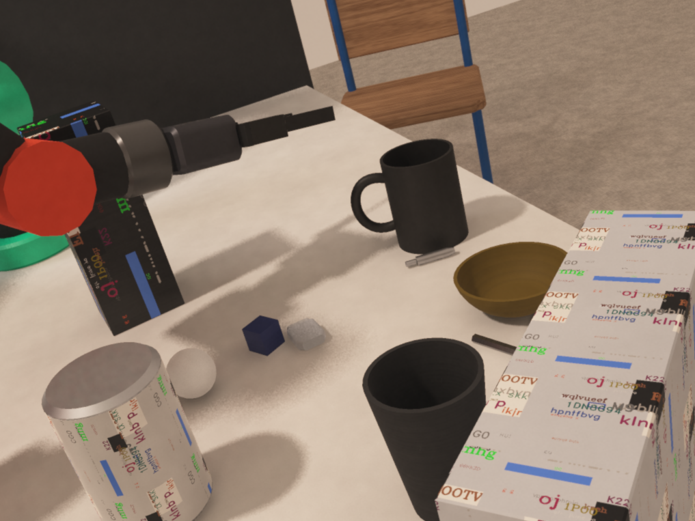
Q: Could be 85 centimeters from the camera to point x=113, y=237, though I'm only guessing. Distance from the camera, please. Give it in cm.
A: 71.3 centimeters.
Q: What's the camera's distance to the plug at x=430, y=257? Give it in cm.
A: 71.8 centimeters.
